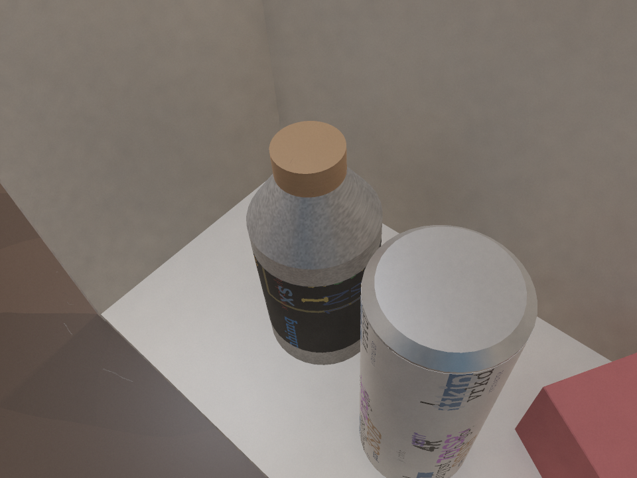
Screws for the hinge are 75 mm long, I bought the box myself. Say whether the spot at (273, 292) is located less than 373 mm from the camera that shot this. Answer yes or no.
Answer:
Yes.
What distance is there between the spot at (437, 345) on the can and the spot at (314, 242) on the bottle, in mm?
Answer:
81 mm.
